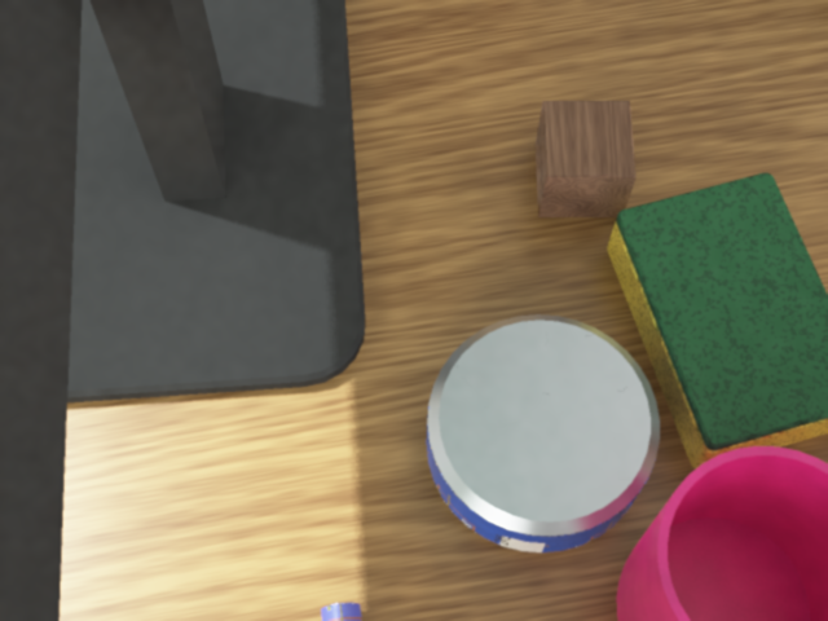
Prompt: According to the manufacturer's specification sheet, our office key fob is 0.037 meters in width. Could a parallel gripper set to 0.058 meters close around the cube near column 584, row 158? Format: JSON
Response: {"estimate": true}

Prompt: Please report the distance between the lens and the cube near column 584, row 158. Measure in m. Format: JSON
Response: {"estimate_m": 0.504}

